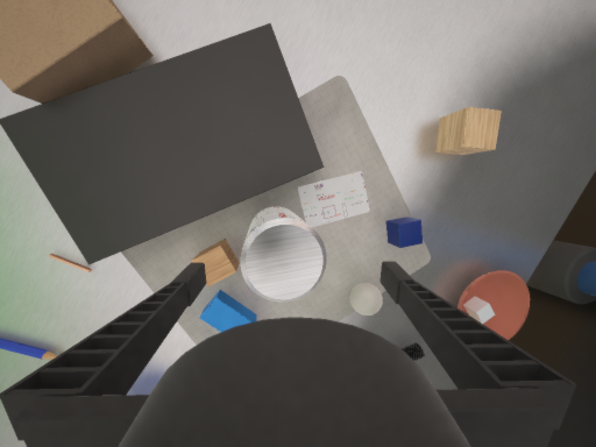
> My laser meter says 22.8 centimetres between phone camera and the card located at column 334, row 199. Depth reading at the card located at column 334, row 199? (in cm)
22.8 cm
